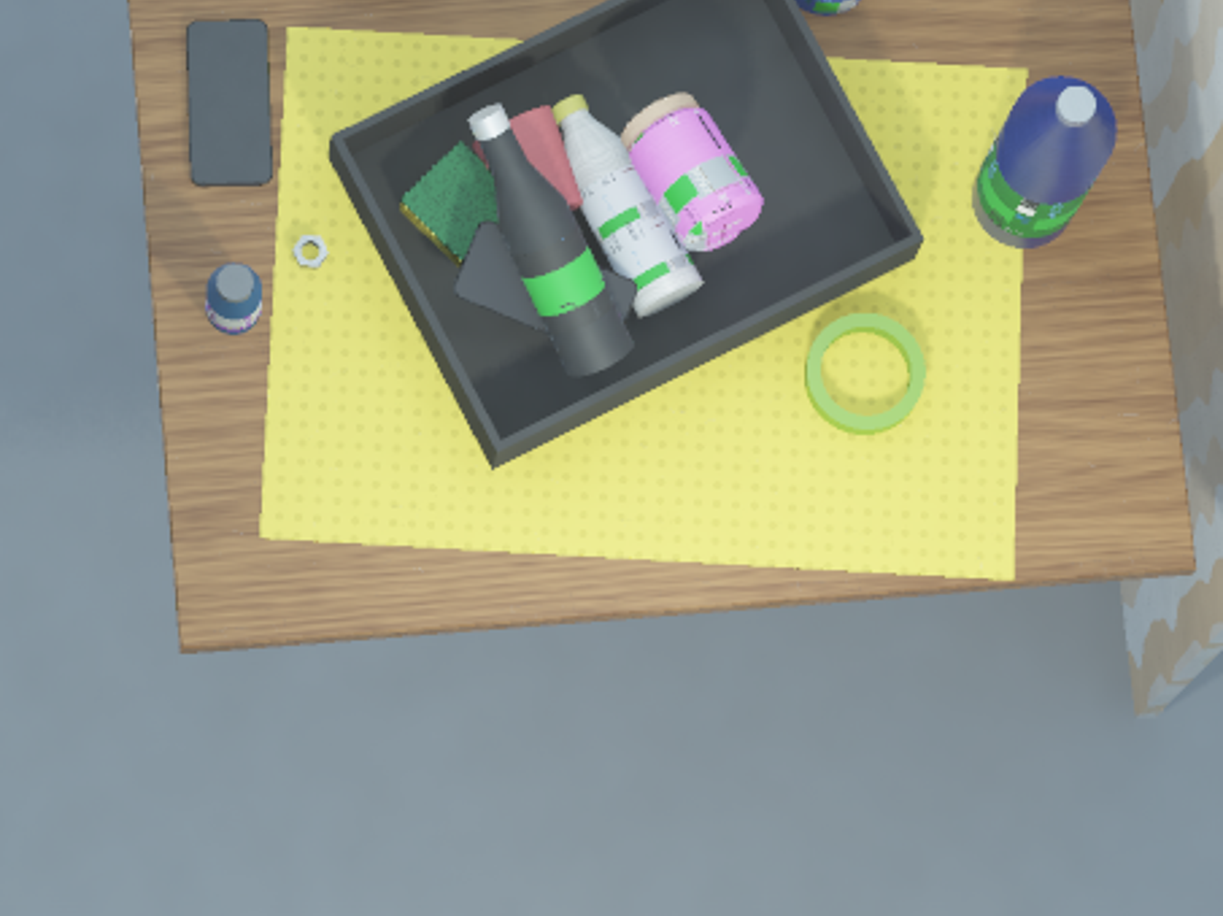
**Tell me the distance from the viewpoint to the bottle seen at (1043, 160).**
16.5 feet.

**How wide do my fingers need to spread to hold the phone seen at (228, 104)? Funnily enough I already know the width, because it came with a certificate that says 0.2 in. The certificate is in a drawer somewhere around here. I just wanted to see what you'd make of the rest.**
I think there's been a mix-up: it looks like 0.2 feet, not 0.2 in.

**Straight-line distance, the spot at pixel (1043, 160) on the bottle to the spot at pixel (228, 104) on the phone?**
That's roughly 2.3 feet.

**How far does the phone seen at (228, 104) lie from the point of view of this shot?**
Close to 17.3 feet.

